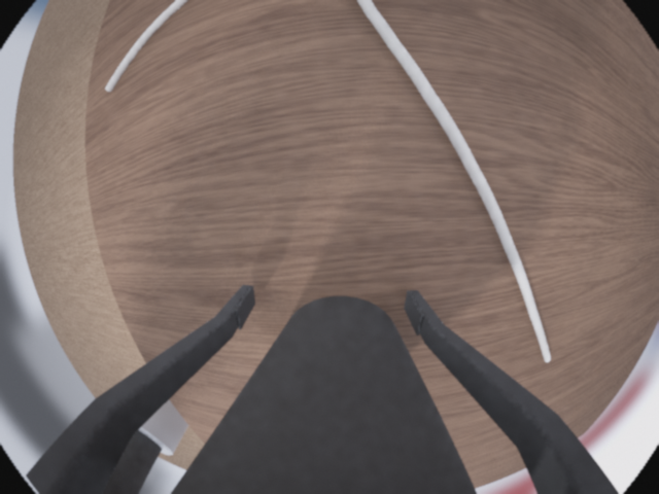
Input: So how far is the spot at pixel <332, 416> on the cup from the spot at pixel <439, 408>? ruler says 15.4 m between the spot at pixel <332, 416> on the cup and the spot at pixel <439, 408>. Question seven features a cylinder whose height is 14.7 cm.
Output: That 15.4 m doesn't fit this picture. I'd estimate 15.4 cm.
